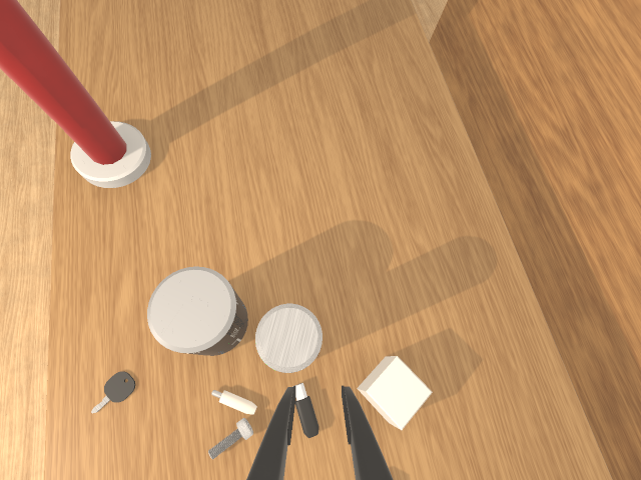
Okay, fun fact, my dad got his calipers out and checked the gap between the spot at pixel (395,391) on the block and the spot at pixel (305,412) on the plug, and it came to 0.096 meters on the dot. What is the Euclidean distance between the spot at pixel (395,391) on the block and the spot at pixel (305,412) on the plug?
0.096 meters.

